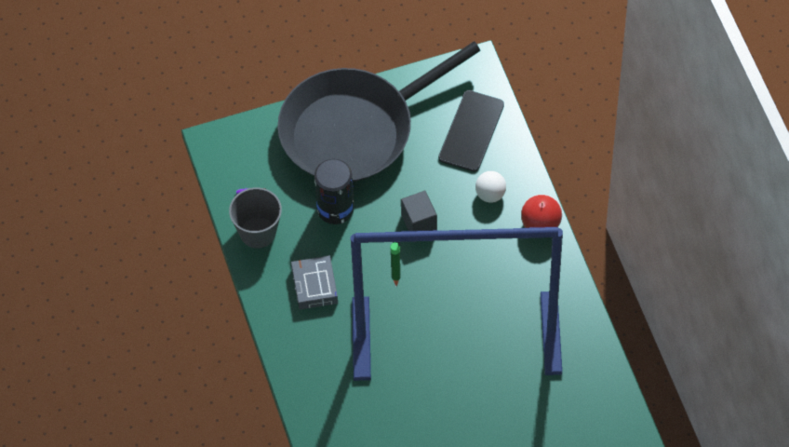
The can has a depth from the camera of 4.78 m.
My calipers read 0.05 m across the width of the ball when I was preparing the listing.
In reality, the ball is 0.05 m wide.
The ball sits 4.61 m from the camera.
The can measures 0.06 m across.
